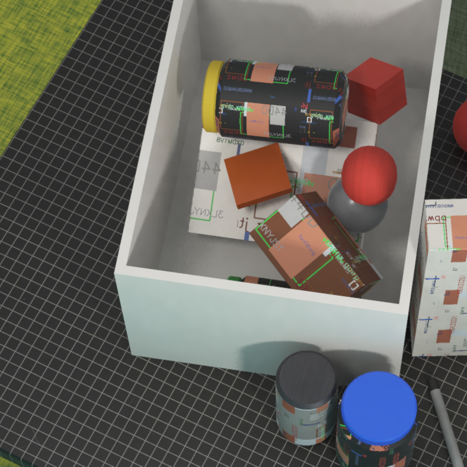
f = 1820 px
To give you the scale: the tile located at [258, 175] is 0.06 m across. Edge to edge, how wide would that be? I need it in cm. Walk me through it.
Physical size ≈ 6.0 cm (given)
Answer: 6.0 cm
